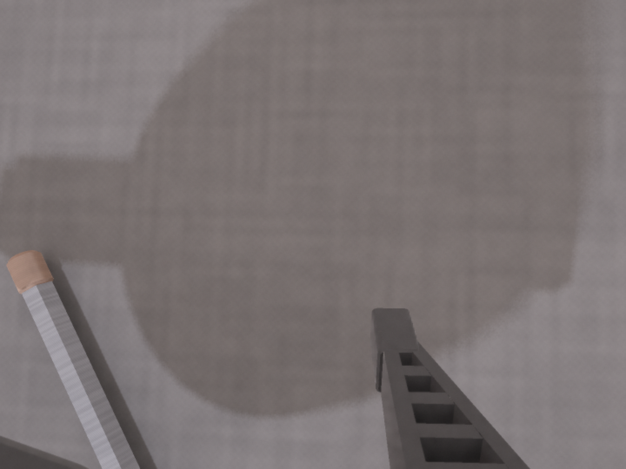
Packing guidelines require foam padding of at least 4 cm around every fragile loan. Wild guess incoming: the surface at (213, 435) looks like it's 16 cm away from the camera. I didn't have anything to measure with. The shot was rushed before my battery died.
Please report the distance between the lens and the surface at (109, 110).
~15.1 cm

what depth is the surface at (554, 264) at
~13.4 cm

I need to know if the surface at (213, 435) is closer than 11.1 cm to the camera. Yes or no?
No

